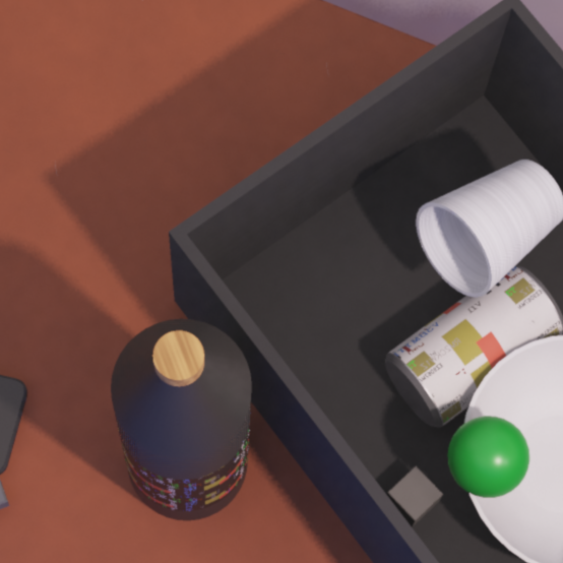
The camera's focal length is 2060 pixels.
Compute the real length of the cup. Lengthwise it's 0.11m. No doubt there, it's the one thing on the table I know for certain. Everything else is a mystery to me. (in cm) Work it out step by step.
Actual size = 11.0 cm, as given
So the length is 11.0 cm.
